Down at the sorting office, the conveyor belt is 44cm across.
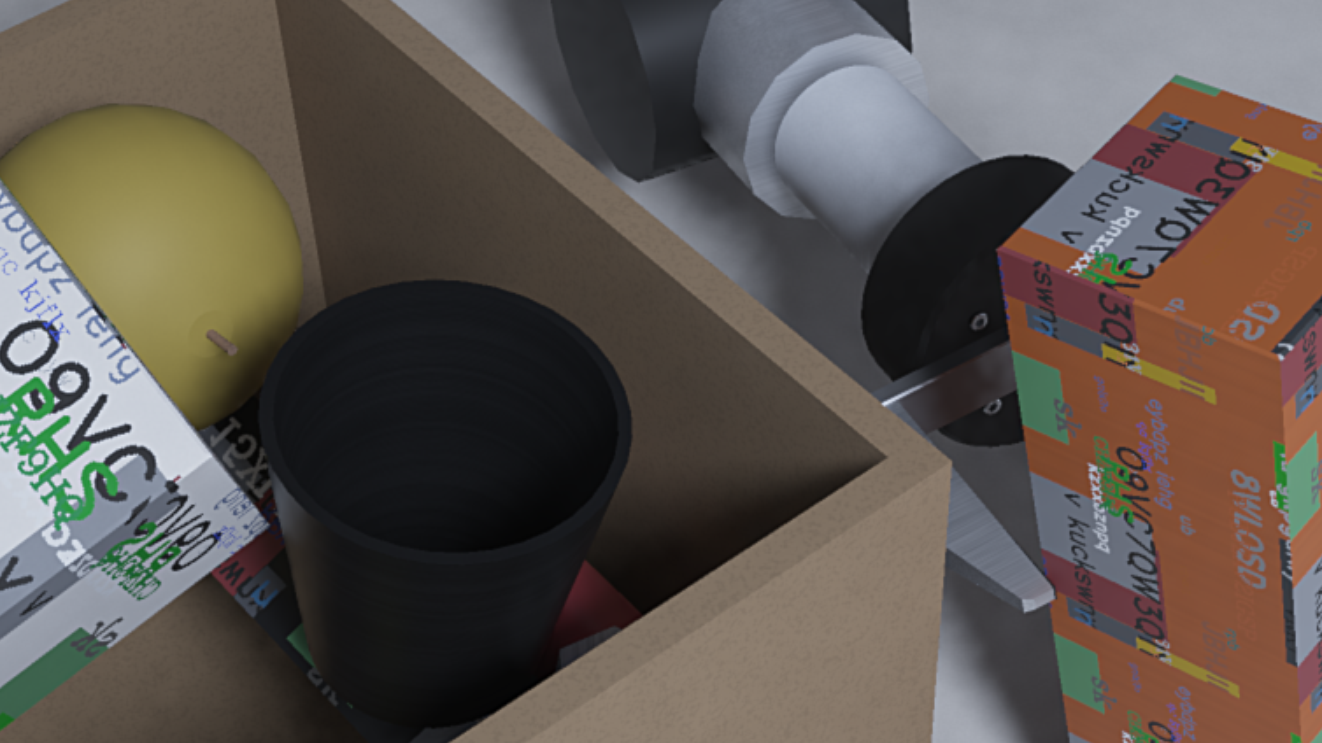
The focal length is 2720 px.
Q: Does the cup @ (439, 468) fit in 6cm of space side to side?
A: no
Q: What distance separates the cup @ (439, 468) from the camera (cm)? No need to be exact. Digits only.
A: 64
